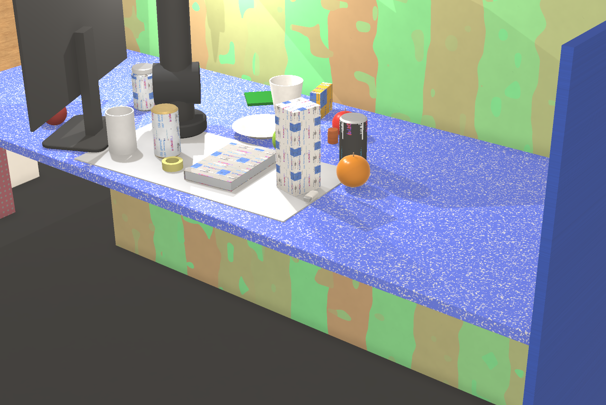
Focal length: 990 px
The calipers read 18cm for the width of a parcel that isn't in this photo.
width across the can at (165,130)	6cm.
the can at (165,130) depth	240cm.
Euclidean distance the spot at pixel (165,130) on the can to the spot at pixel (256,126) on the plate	30cm.
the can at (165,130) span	13cm.
